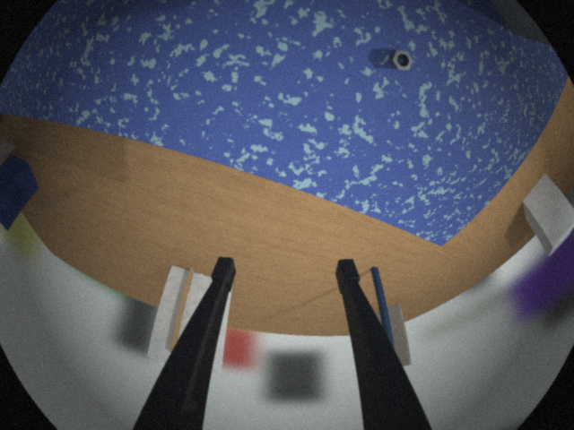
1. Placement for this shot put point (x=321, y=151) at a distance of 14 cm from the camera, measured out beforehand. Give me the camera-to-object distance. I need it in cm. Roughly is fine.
That's 14 cm.
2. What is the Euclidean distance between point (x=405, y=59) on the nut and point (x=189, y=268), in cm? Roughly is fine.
It comes to 261 cm.
